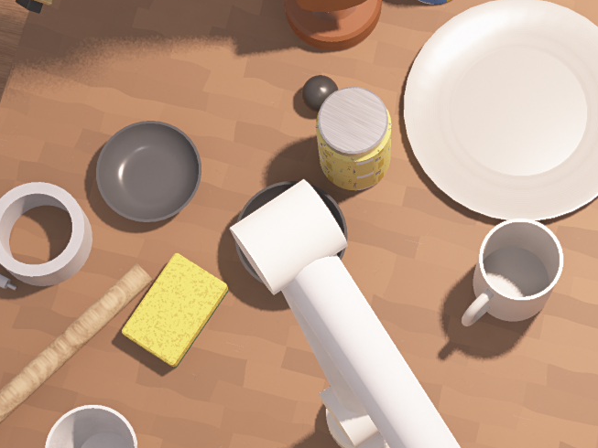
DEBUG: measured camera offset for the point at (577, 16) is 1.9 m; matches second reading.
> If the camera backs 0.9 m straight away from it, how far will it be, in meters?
2.8
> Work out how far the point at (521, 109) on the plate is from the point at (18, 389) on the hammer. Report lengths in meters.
0.66
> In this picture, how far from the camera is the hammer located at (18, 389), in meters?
1.81
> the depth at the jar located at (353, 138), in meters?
1.74
